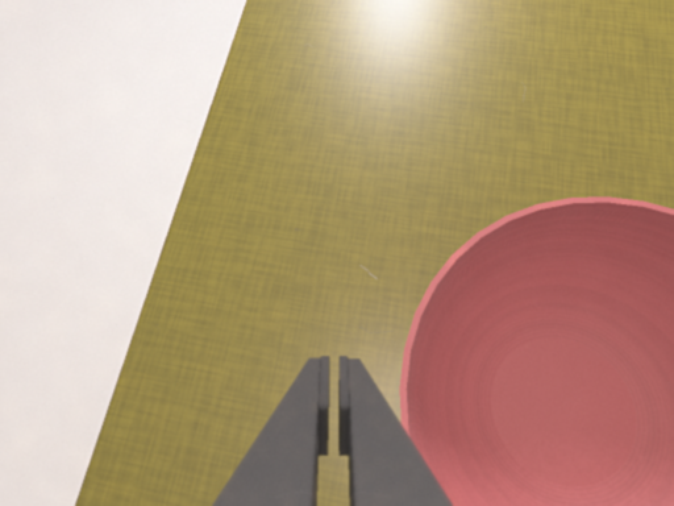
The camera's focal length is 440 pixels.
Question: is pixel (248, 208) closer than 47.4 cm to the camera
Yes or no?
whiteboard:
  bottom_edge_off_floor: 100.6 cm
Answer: yes

